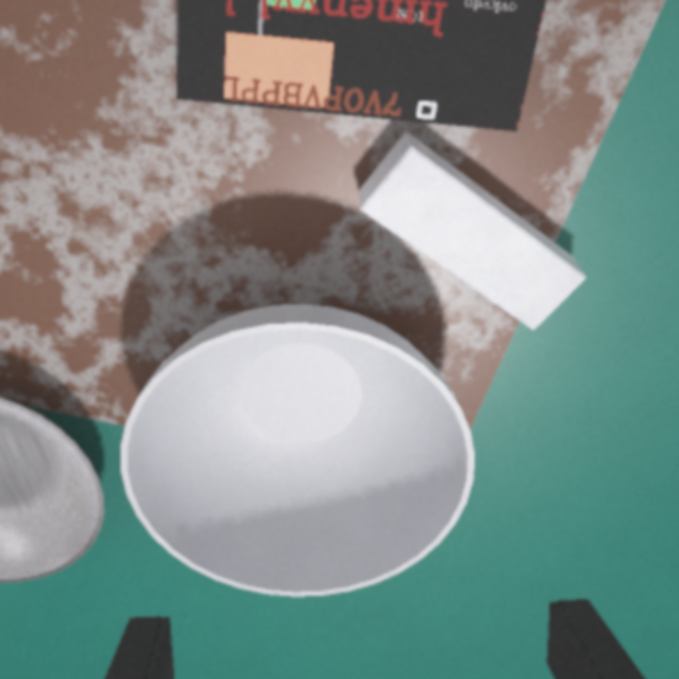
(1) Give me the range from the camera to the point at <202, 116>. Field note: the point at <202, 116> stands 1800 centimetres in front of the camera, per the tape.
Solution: That 1800 centimetres doesn't fit this picture. I'd estimate 36.1 centimetres.
